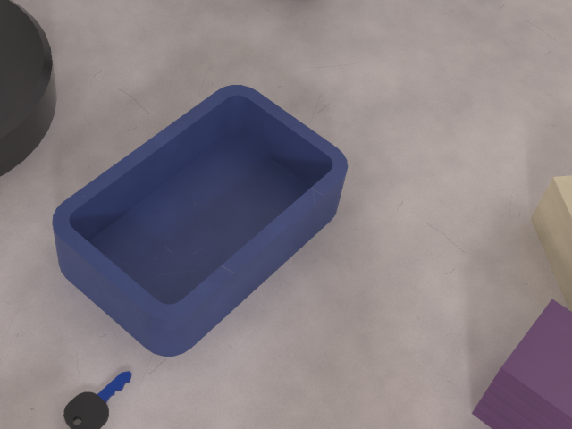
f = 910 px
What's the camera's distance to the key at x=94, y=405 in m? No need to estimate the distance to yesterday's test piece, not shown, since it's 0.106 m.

0.41

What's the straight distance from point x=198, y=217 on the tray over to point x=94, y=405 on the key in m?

0.116

